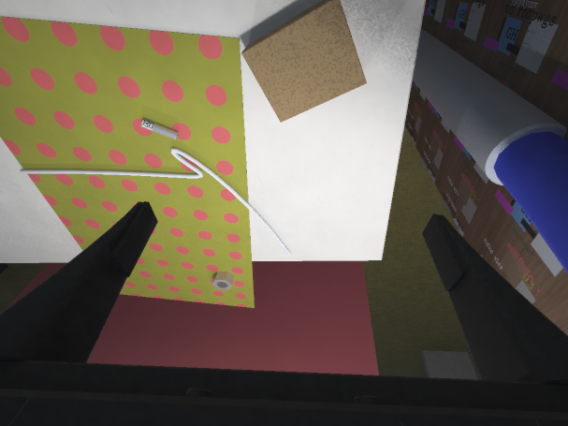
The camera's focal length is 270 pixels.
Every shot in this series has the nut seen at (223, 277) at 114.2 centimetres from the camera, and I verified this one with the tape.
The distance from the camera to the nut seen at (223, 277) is 114.2 centimetres.
